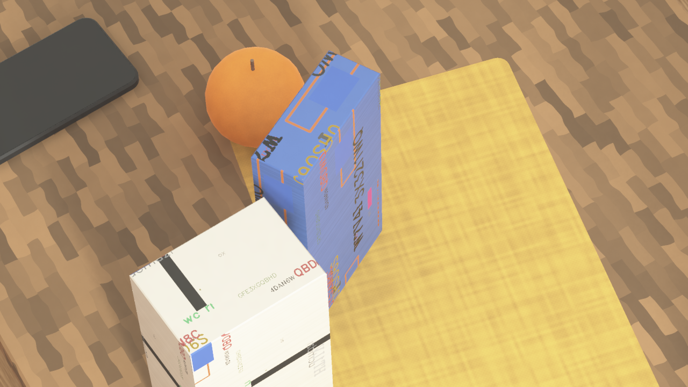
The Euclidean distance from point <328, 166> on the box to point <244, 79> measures 0.2 metres.
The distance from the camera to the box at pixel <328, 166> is 1.3 metres.
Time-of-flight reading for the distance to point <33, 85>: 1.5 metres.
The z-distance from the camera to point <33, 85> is 1.5 metres.
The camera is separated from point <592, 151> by 1.5 metres.
